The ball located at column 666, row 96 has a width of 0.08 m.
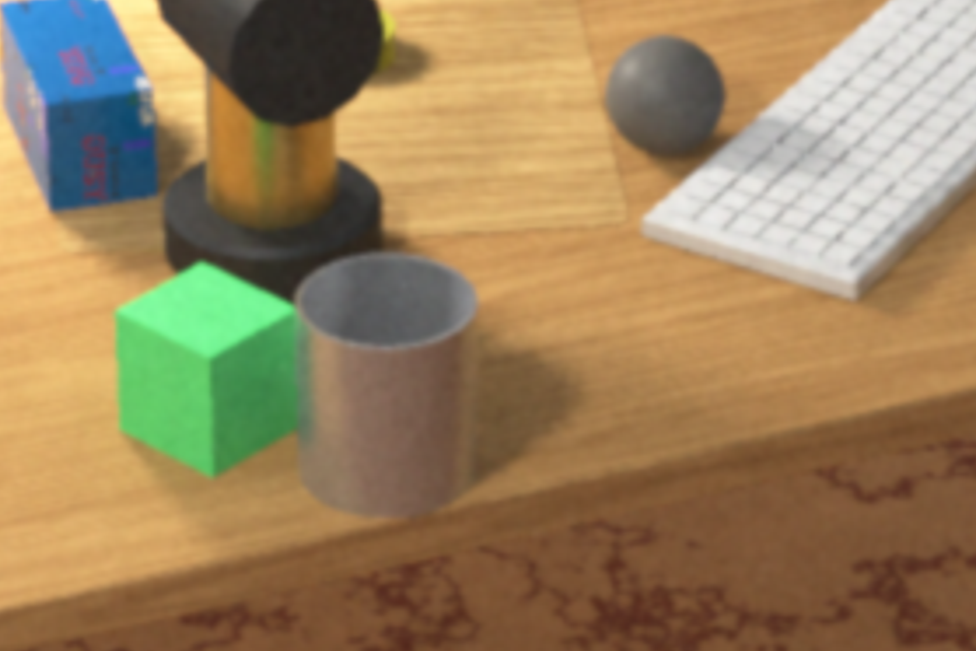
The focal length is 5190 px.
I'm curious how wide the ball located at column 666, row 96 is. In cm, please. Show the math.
True size = 8.0 cm (your figure)
So the width is 8.0 cm.
